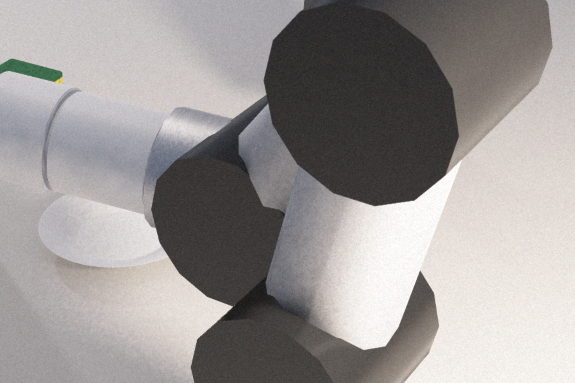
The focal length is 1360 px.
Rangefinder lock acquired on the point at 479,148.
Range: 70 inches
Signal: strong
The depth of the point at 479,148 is 70 inches.
